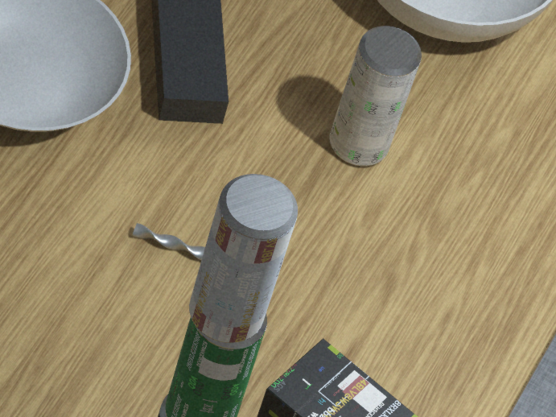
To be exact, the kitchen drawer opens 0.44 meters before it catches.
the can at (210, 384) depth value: 2.09 meters
